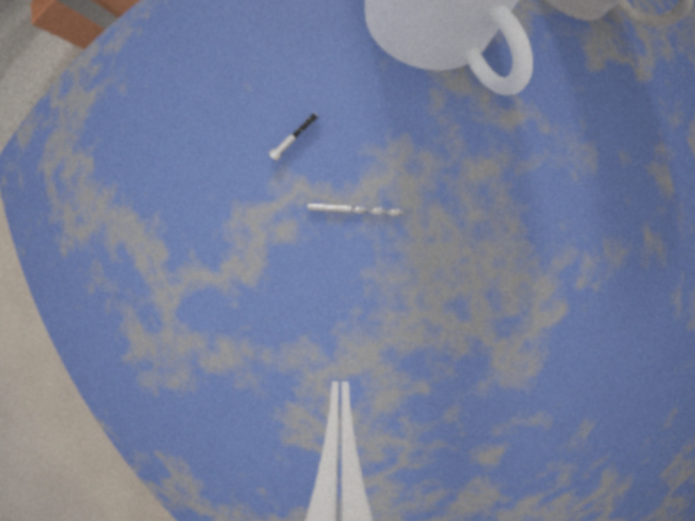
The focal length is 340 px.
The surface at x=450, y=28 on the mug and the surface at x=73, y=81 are 30.2 cm apart.
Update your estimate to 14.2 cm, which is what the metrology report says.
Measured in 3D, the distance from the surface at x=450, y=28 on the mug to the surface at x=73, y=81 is 14.2 cm.
